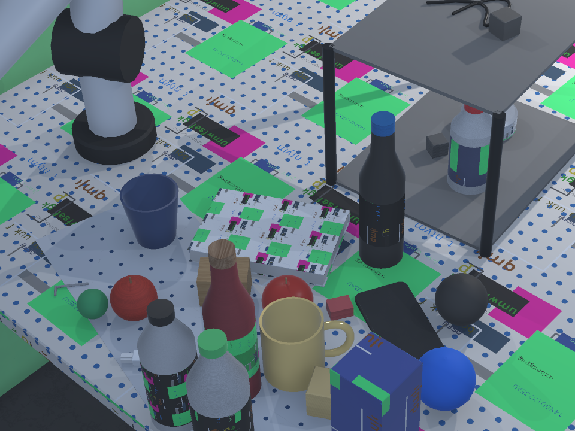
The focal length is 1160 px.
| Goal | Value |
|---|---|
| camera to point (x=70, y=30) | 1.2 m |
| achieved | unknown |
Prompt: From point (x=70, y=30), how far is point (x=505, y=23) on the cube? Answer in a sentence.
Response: Measured in 3D, the distance from point (x=505, y=23) on the cube to point (x=70, y=30) is 0.6 m.

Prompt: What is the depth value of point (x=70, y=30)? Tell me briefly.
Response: The camera sees point (x=70, y=30) at a depth of 1.63 m.

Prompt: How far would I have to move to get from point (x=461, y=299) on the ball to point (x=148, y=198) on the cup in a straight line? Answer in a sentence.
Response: A string stretched from point (x=461, y=299) on the ball to point (x=148, y=198) on the cup would measure 0.47 m.

